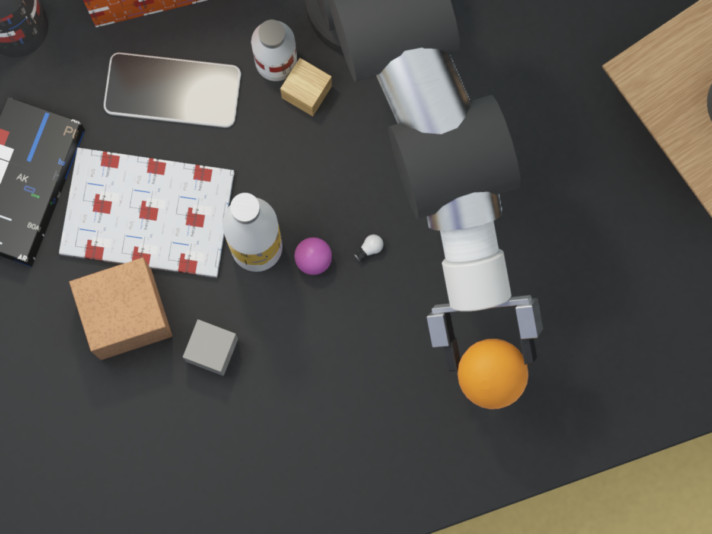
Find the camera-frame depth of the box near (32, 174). 7.1ft
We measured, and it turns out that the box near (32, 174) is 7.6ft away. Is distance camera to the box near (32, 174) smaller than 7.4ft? no
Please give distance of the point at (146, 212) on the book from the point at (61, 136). 0.5ft
